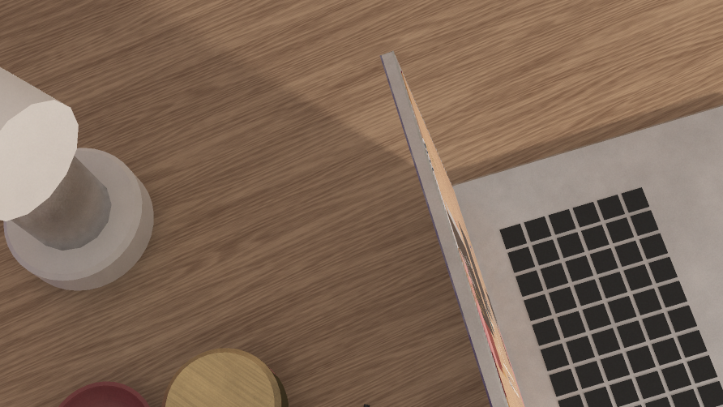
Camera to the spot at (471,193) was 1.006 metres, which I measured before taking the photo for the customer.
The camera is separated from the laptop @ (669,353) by 0.921 metres.
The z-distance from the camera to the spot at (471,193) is 1.006 metres.
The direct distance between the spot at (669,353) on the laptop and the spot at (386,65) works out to 0.416 metres.
